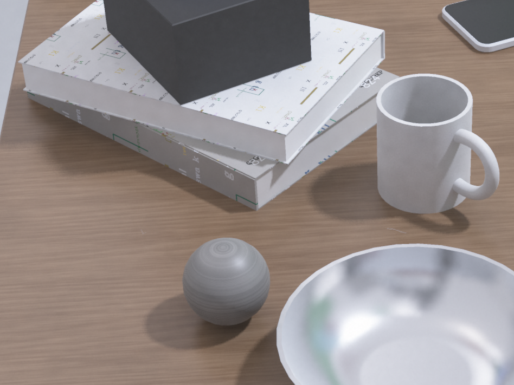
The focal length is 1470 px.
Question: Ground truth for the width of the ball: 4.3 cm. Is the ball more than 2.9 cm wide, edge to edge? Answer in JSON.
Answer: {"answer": true}

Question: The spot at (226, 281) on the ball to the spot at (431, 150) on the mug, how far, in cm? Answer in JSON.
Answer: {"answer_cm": 14.4}

